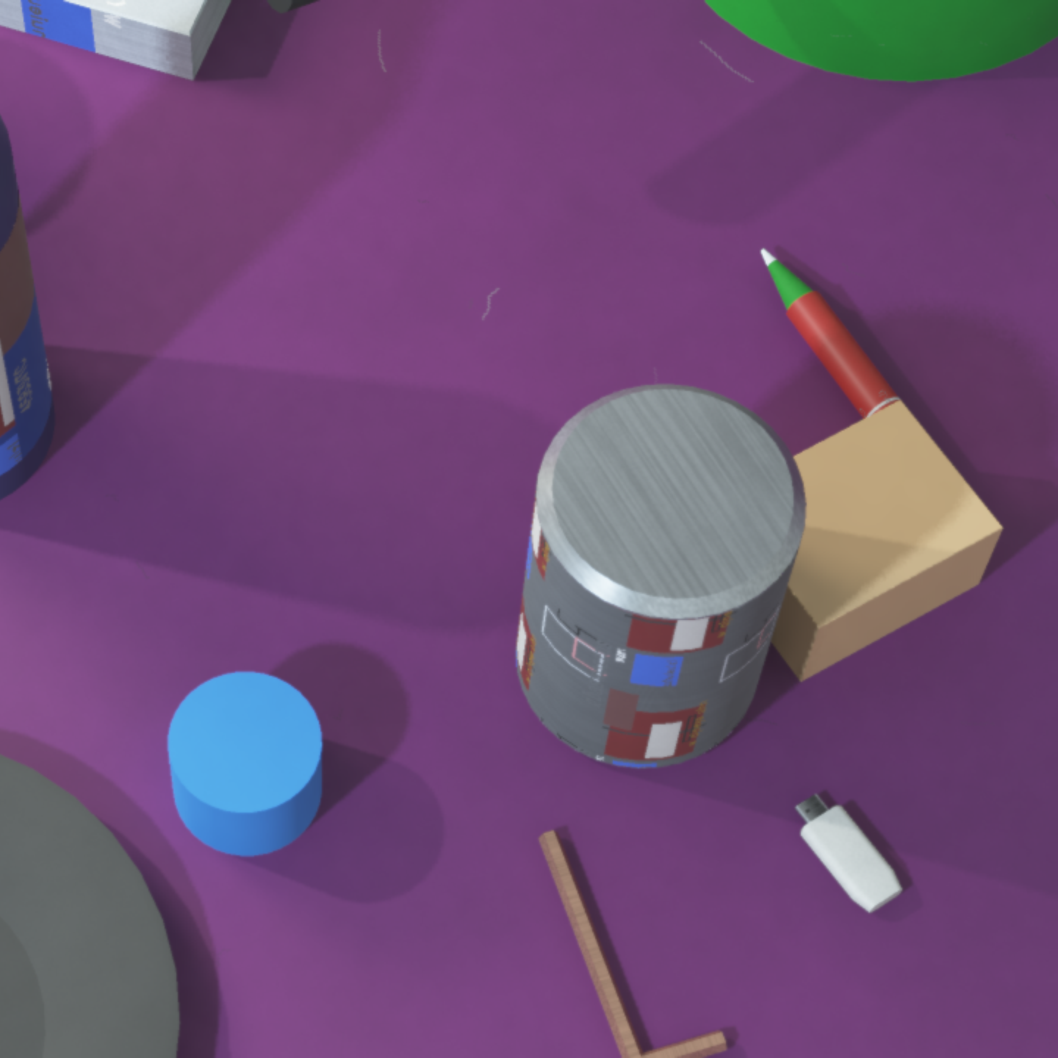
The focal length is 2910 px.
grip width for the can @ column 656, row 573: 71mm.
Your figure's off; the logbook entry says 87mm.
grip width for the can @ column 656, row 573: 87mm.
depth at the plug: 1056mm.
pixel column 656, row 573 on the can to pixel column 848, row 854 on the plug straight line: 158mm.
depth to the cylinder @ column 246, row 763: 1049mm.
